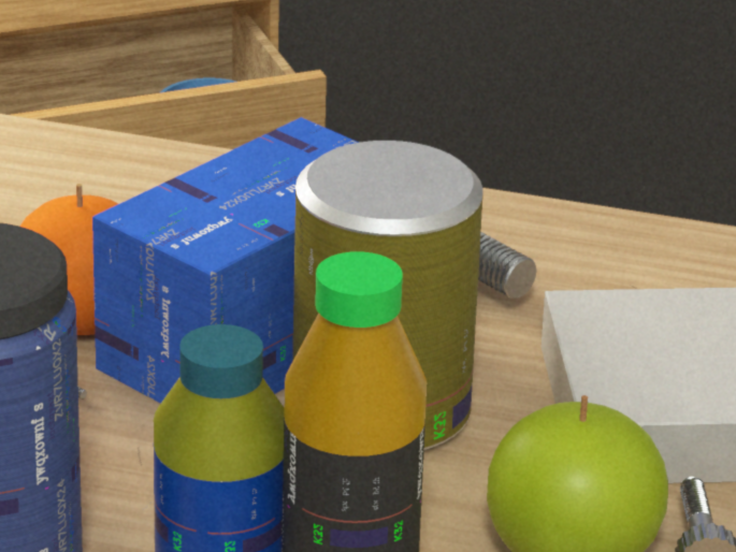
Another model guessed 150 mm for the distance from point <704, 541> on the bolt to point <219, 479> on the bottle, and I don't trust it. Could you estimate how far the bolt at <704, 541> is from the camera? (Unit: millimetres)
I'd estimate 1088 mm.

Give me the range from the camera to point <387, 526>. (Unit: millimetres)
Around 1032 mm.

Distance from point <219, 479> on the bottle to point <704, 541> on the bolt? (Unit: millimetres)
My estimate is 187 mm.

